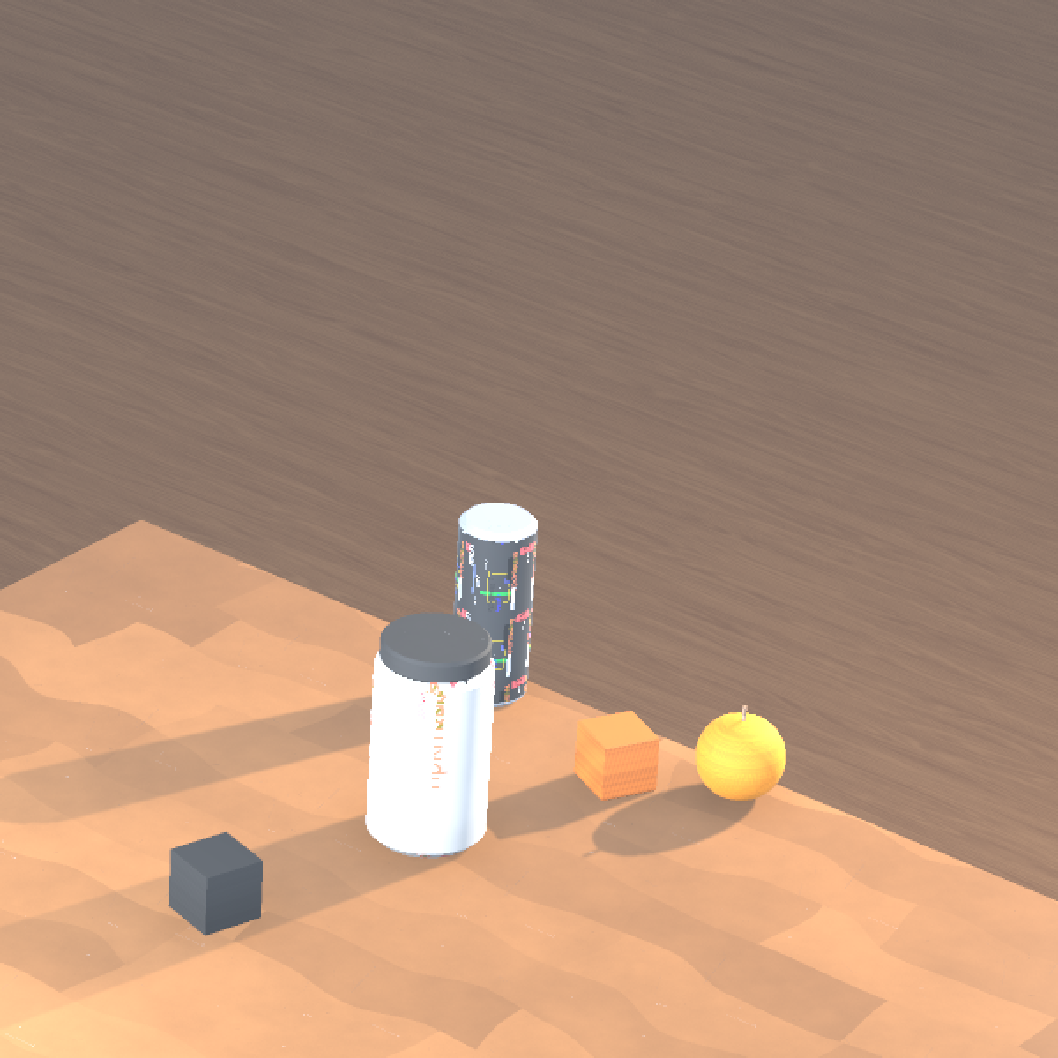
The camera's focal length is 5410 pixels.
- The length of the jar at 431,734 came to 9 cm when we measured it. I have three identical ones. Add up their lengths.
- 27 cm
